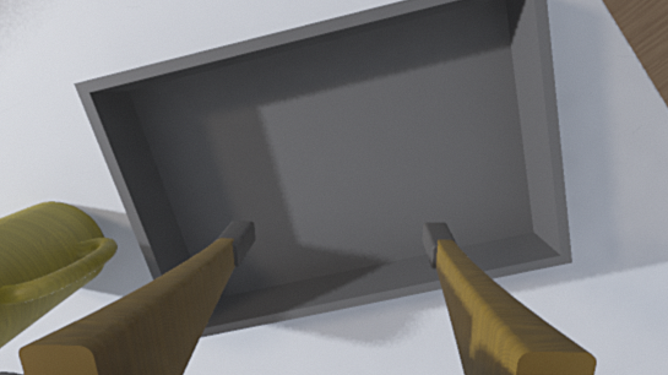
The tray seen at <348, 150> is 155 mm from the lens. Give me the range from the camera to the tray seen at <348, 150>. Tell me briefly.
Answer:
155 mm from the camera.
